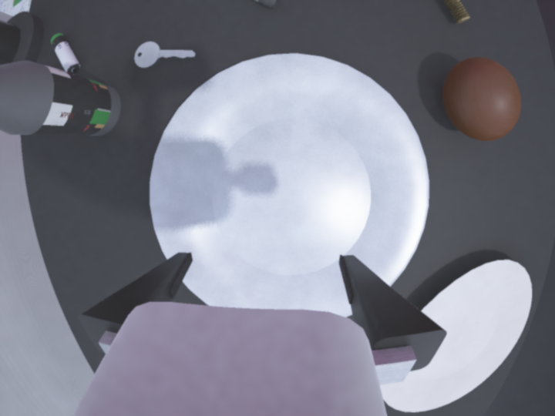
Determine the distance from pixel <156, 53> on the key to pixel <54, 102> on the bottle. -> Around 9 centimetres
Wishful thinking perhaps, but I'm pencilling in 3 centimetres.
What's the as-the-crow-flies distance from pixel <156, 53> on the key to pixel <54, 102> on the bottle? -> Around 9 centimetres
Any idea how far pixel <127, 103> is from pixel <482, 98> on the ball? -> Around 26 centimetres
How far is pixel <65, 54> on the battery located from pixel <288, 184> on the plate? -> Around 23 centimetres
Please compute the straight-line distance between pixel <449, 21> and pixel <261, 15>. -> Around 17 centimetres
